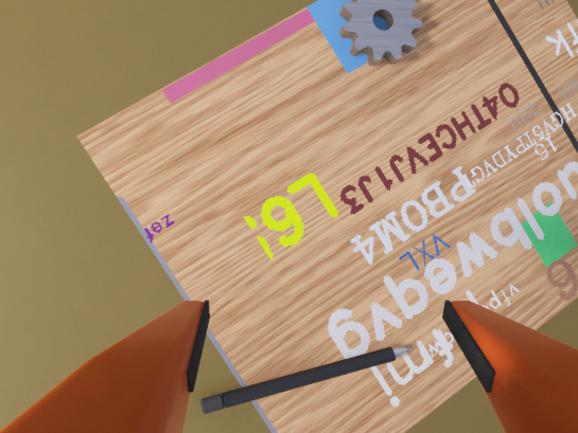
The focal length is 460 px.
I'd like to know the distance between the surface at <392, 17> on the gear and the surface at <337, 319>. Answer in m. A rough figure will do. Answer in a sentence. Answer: The distance from the surface at <392, 17> on the gear to the surface at <337, 319> is 0.16 meters.
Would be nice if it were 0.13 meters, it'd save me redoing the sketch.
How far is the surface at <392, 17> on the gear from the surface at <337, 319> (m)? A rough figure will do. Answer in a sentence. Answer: The direct distance between the surface at <392, 17> on the gear and the surface at <337, 319> works out to 0.16 meters.
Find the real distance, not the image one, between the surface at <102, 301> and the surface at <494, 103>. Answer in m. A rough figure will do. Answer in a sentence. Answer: The vector from the surface at <102, 301> to the surface at <494, 103> has a length of 0.23 meters.
